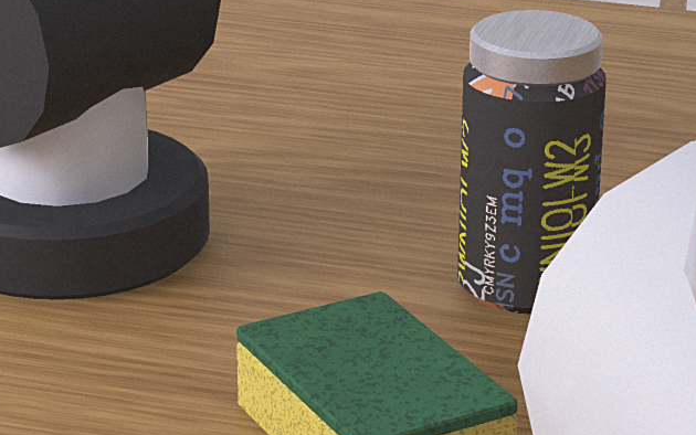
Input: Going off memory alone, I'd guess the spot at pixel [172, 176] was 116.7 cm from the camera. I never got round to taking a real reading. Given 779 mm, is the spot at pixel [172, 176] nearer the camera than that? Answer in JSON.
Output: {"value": false}
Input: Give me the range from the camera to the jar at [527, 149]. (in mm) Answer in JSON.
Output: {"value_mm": 929}
